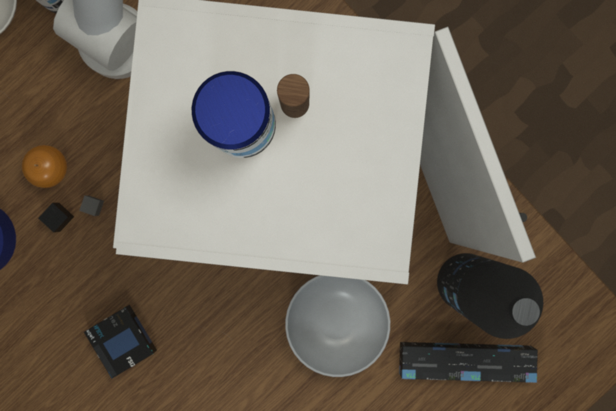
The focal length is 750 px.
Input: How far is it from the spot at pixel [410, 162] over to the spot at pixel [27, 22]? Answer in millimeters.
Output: 693 millimetres.
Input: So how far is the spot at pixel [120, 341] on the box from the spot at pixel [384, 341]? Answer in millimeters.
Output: 388 millimetres.
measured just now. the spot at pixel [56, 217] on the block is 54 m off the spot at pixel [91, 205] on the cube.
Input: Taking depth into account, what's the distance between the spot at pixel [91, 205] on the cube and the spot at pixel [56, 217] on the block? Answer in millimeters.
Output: I think there's been a mix-up: it looks like 54 millimetres, not 54 m.
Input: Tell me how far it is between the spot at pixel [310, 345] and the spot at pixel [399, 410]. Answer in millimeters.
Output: 170 millimetres.
